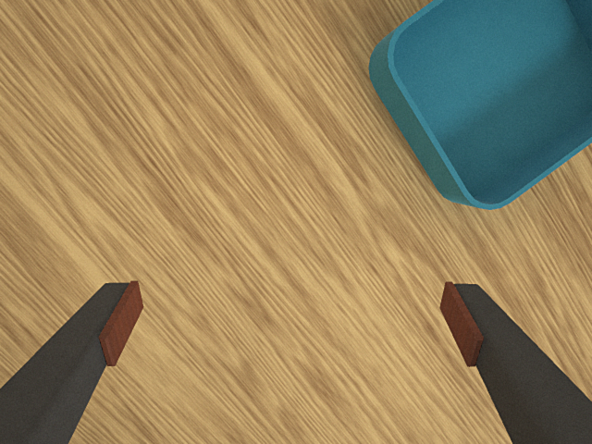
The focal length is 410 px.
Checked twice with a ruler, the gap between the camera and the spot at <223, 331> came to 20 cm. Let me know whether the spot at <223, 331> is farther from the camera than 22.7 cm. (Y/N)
N

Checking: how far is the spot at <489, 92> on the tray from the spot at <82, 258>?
20.4 cm

